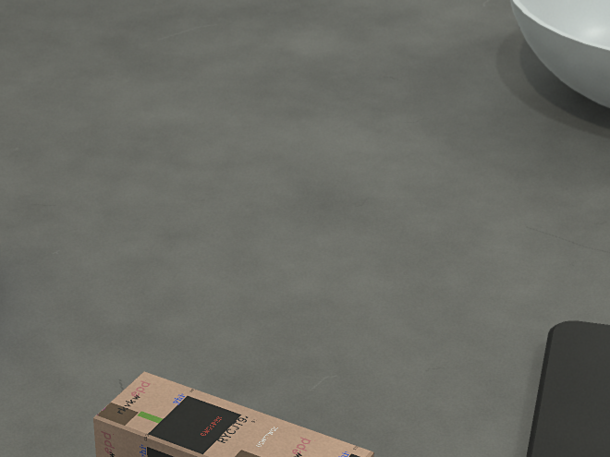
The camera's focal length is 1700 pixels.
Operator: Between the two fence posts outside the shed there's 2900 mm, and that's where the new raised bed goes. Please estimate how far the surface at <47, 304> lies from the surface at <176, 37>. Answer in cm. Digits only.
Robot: 26.6
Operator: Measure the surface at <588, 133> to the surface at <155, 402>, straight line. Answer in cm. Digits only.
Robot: 37.2
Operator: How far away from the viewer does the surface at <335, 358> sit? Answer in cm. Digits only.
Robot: 66.8
